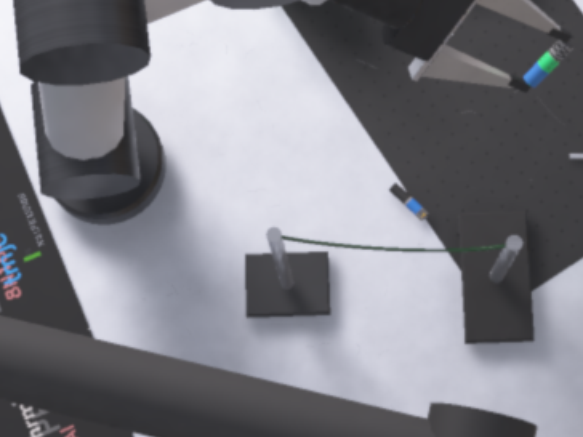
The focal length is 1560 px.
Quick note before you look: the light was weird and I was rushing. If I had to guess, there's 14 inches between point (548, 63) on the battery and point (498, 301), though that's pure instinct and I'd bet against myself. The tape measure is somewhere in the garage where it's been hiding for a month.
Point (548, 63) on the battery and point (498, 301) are 9.5 inches apart.
